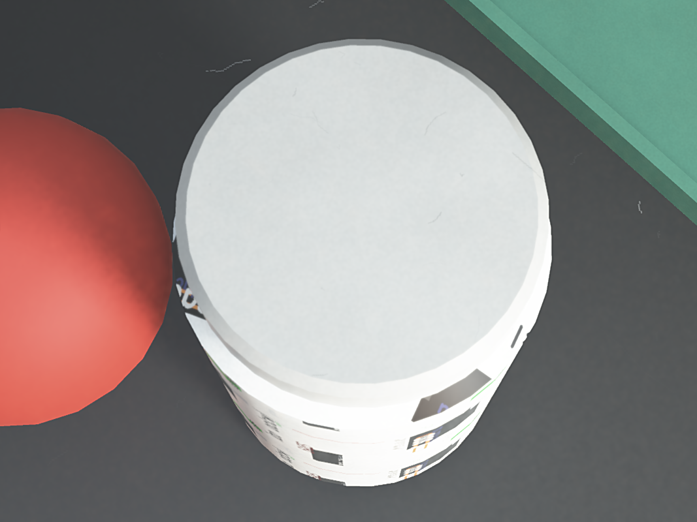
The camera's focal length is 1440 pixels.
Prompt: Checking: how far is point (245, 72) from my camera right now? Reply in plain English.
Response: Around 38.4 cm.

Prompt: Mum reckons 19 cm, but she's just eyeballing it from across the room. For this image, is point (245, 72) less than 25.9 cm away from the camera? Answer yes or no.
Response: No.

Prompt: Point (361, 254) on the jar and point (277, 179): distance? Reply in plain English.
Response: Close to 1.9 cm.

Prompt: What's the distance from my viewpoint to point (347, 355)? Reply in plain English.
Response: About 23.2 cm from the camera.

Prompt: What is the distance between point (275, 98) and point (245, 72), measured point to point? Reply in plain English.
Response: approx 14.4 cm

